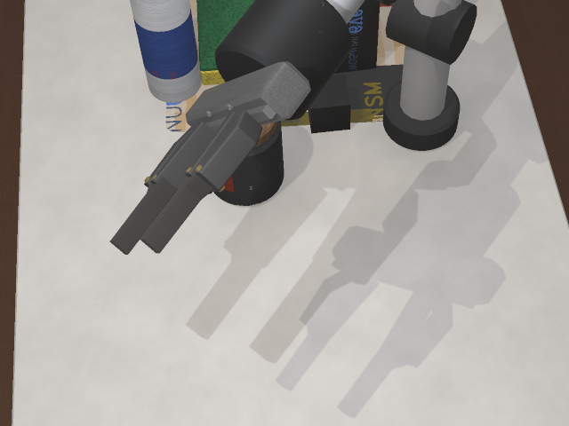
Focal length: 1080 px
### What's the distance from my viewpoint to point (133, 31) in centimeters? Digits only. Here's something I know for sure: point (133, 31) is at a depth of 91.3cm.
91.3

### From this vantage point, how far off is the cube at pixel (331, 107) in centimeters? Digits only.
82.3

